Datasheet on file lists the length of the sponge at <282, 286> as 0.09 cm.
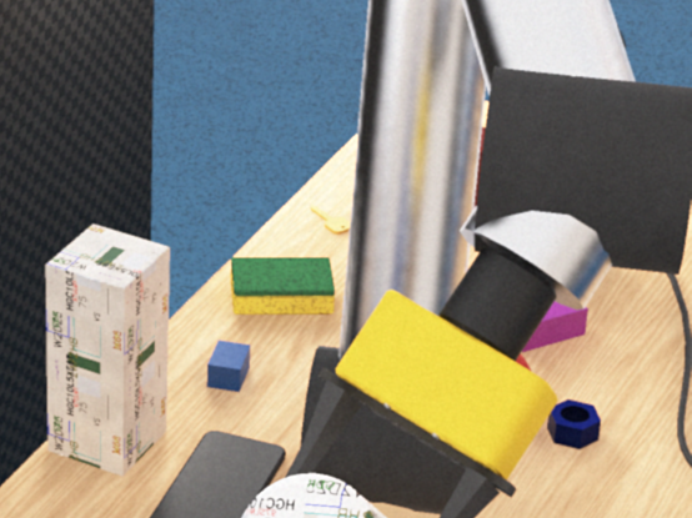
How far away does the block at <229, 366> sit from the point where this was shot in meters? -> ~2.07 m
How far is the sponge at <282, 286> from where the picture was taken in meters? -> ~2.18 m
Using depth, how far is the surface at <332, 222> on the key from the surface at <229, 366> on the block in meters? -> ~0.29 m
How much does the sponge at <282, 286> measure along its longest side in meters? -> Roughly 0.09 m. The 0.09 cm figure must have the wrong number or unit.
